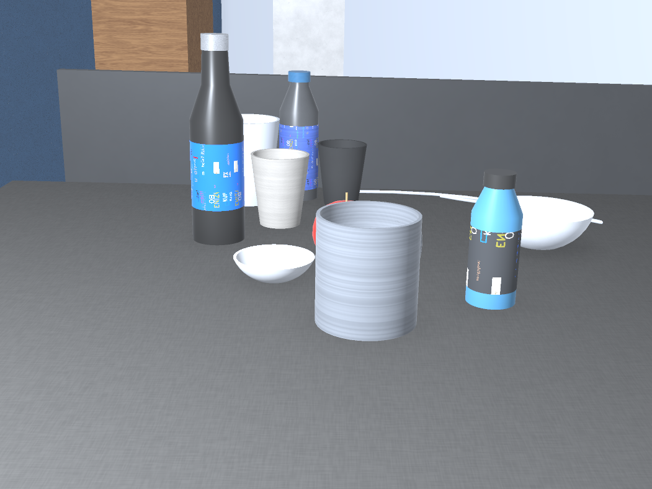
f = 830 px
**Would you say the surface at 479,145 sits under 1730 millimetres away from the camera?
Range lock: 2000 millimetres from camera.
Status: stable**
no

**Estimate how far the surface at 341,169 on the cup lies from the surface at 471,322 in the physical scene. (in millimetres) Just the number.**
551

